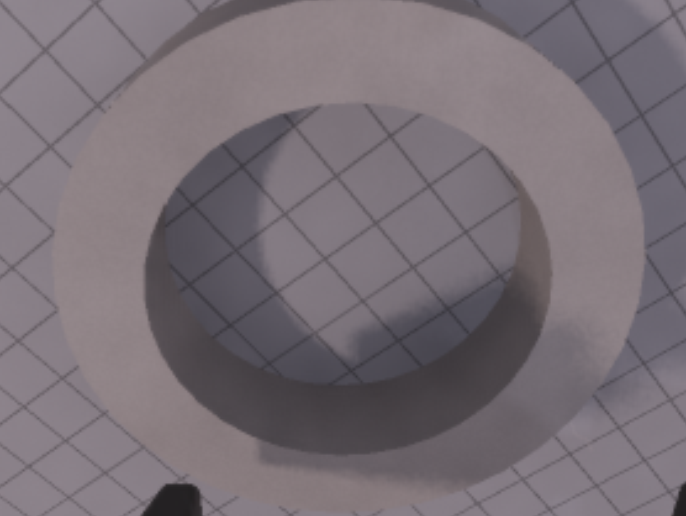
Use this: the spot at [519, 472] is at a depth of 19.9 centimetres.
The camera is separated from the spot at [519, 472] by 19.9 centimetres.
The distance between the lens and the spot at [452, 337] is 17.9 centimetres.
